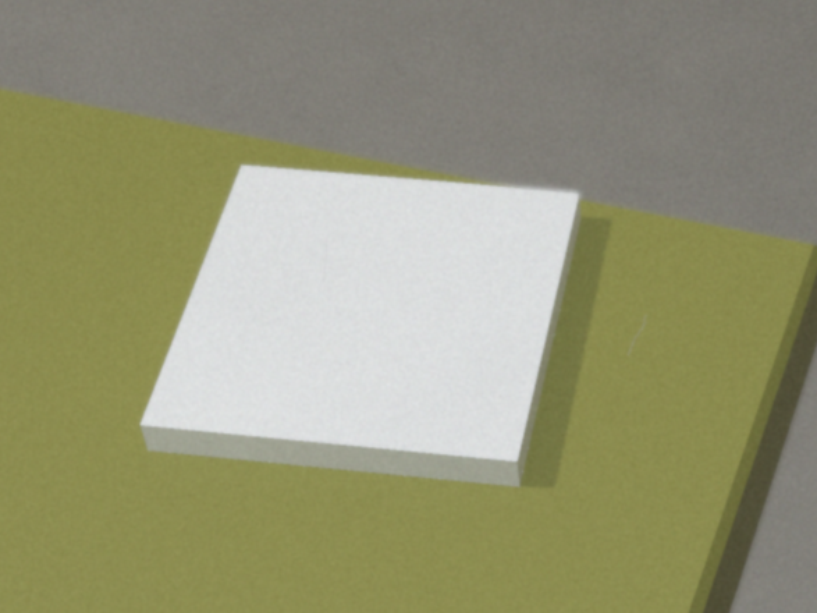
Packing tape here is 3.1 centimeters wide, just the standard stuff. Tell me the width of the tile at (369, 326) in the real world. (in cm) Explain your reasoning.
Depth: about 40.7 cm
Opposite edges: (189, 304), (552, 340)
Apparent size = sqrt((552 - 189)^2 + (340 - 304)^2) = 365 px
Focal length: about 2160 px
Real size = depth * apparent size / focal length = 40.7 * 365 / 2160 = 6.9 cm
